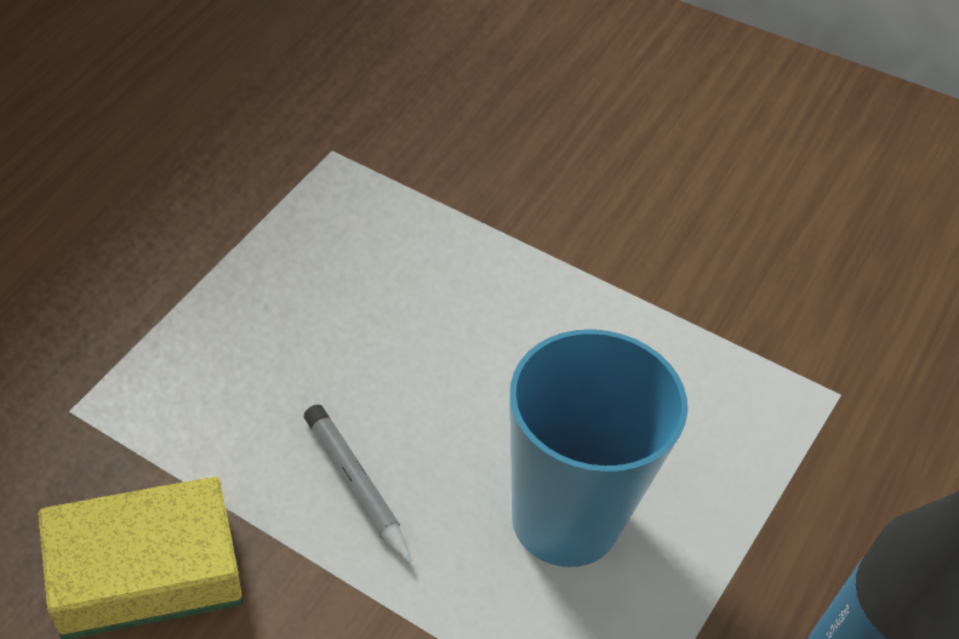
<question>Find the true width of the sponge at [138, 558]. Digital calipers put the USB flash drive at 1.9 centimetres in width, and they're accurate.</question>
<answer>Approx. 9.7 centimetres.</answer>
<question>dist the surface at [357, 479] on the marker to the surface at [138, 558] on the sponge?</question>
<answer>Approx. 13 centimetres.</answer>
